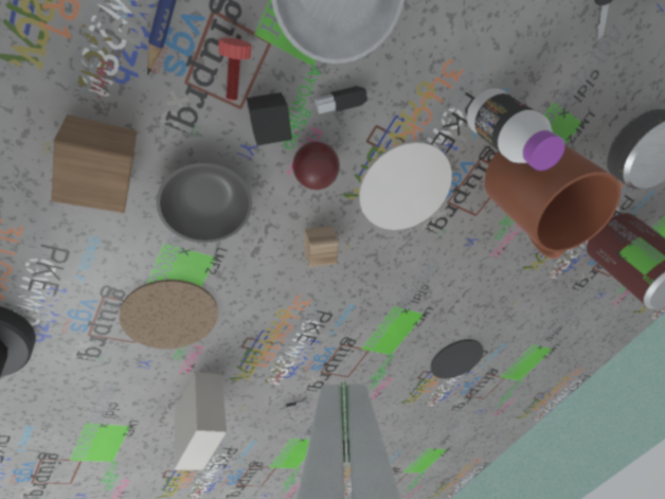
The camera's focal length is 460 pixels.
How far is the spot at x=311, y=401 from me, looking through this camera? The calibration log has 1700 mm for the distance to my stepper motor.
About 663 mm.
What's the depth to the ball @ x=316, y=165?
Depth: 390 mm.
